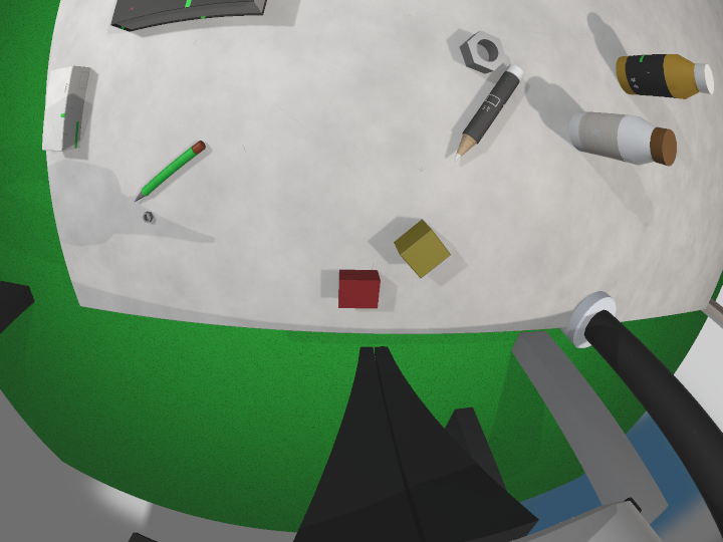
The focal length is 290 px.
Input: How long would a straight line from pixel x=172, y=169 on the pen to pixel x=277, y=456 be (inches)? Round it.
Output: approx. 73 inches
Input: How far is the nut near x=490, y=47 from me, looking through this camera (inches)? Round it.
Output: approx. 7 inches
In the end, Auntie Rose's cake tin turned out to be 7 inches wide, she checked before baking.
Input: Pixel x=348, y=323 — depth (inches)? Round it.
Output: approx. 12 inches
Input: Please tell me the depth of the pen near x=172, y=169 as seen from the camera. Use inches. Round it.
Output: approx. 8 inches
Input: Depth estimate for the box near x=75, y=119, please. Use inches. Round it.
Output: approx. 6 inches
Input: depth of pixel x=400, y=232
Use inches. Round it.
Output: approx. 10 inches
